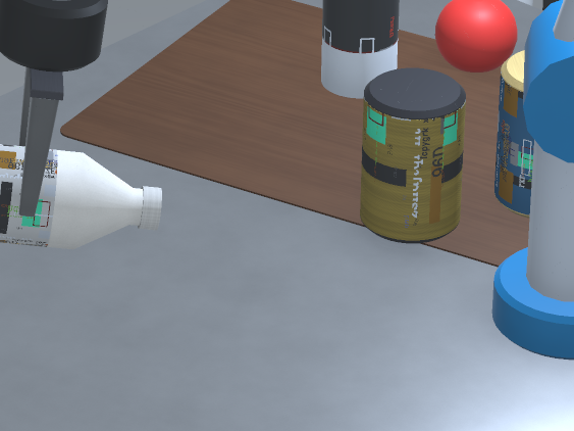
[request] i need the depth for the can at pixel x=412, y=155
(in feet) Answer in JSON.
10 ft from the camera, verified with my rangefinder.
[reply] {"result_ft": 10}
